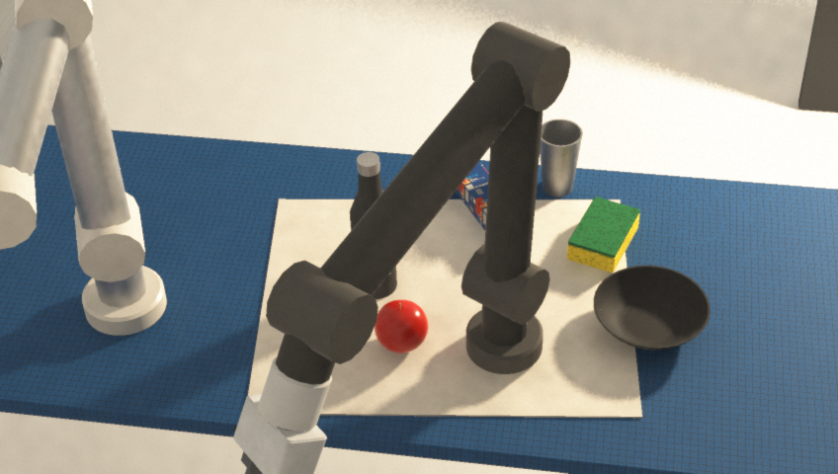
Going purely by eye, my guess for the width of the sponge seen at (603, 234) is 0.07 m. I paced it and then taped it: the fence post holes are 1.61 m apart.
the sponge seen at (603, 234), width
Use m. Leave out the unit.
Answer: 0.08
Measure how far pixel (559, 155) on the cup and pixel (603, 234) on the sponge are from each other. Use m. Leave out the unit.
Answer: 0.14
